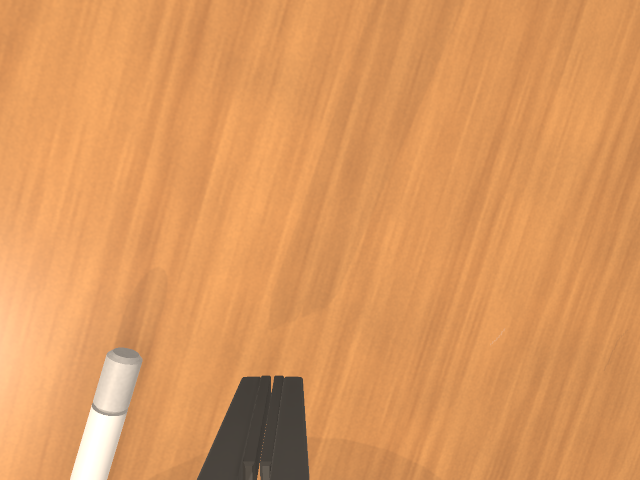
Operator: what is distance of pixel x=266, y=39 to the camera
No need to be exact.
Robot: 11cm
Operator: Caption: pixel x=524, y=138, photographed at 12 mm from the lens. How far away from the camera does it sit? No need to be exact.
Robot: It looks closer to 12cm, so I'd double-check that 12 mm.
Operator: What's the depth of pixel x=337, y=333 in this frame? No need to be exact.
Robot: 12cm
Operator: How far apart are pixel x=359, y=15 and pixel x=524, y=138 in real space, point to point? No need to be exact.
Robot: 5cm
